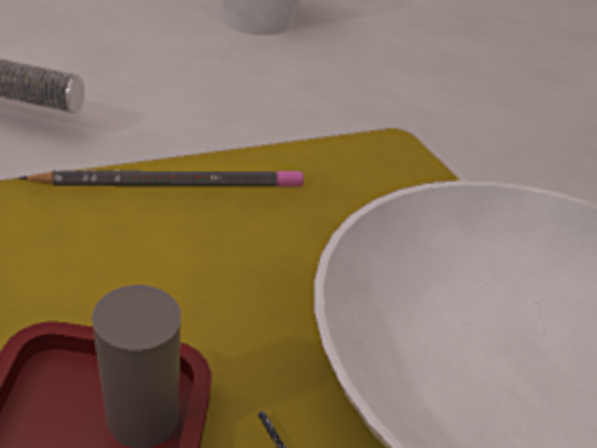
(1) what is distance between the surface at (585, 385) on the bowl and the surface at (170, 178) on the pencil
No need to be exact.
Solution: 20 centimetres
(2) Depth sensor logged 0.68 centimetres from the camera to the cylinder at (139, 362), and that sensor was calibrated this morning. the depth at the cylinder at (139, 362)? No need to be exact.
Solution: I think there's been a mix-up: it looks like 15 centimetres, not 0.68 centimetres.
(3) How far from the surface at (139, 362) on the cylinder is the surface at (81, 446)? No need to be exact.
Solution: 5 centimetres
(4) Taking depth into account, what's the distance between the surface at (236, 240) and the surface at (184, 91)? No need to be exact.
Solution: 15 centimetres
